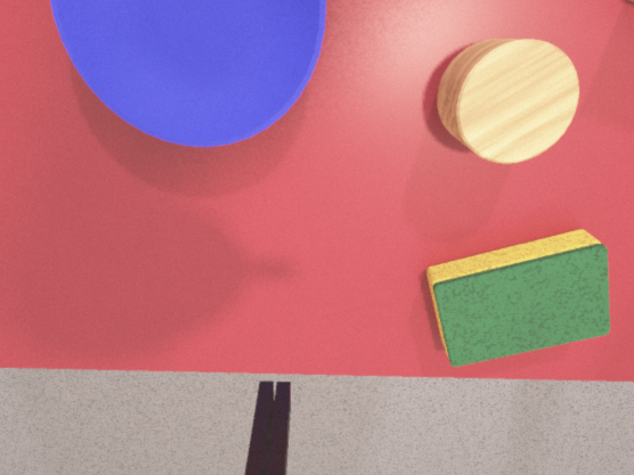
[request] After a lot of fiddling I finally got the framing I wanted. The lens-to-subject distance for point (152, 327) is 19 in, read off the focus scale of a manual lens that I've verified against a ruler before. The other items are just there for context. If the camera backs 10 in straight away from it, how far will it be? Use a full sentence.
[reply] That would be 29 in.
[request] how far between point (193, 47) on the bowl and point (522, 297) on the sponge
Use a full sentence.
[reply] Taking depth into account, point (193, 47) on the bowl and point (522, 297) on the sponge are 14.2 in apart.
